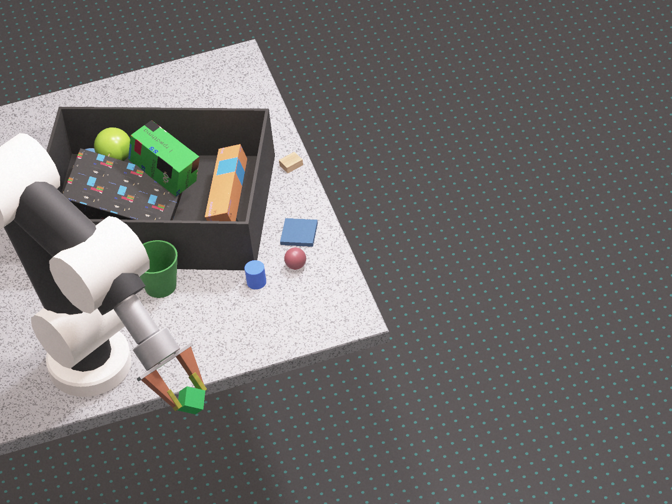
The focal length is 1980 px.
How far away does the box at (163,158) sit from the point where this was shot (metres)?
3.57 metres.
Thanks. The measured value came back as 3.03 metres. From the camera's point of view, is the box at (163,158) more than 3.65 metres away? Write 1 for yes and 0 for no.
0
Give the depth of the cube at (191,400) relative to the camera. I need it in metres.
2.69 metres.
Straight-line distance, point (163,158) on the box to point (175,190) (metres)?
0.06 metres.
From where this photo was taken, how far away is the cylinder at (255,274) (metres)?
2.97 metres.
